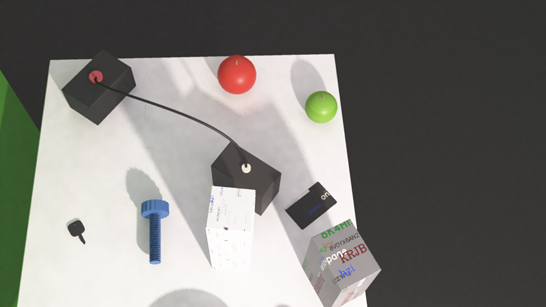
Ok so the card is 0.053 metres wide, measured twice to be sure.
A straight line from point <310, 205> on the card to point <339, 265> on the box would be 0.223 metres long.
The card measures 0.053 metres across.
